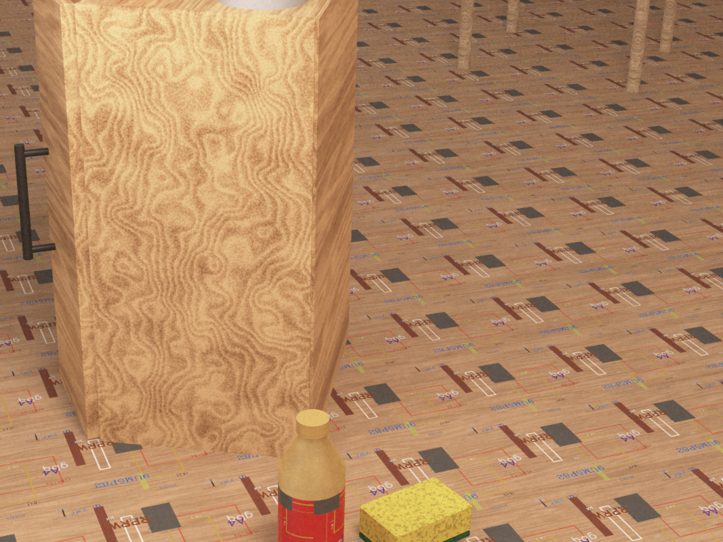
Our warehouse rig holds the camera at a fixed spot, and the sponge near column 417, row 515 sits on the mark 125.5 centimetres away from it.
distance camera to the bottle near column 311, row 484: 115.7 centimetres.
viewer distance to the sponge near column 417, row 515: 125.5 centimetres.
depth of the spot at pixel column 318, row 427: 115.3 centimetres.
